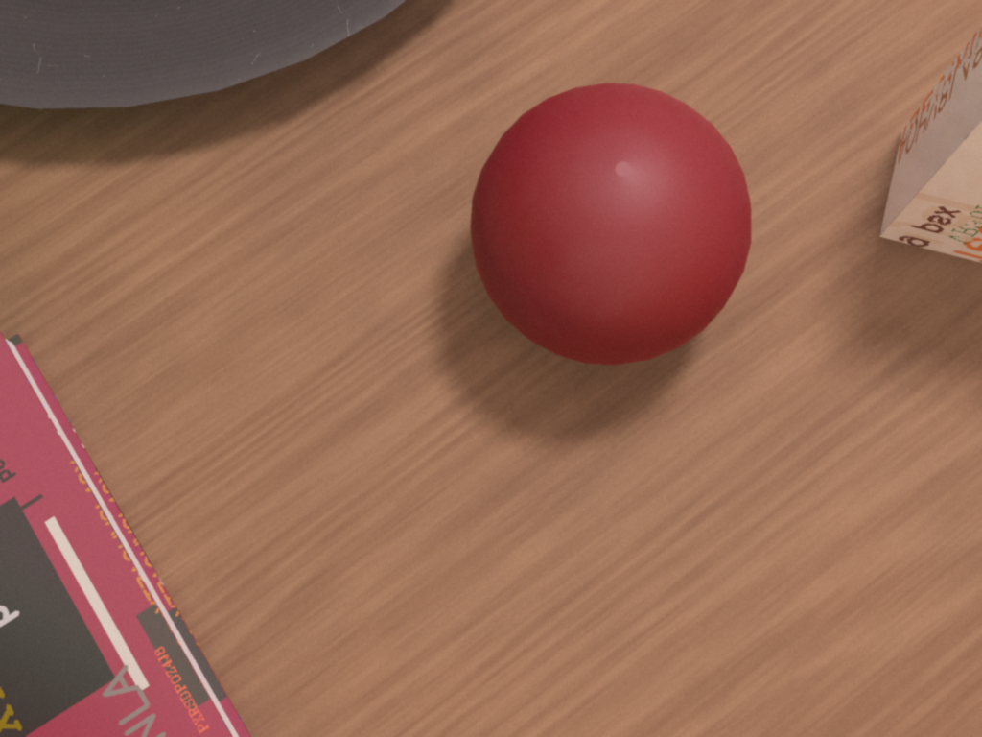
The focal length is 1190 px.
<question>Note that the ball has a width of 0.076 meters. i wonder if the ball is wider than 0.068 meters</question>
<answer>Yes.</answer>
